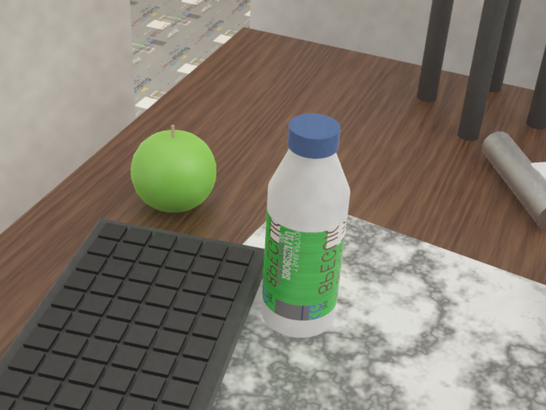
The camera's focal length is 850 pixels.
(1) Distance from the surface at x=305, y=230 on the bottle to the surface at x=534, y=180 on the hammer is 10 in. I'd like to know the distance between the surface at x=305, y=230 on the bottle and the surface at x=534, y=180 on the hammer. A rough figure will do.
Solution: 10 in
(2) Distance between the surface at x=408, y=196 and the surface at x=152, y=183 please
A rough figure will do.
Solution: 8 in
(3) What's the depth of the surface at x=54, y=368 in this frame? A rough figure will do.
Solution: 19 in
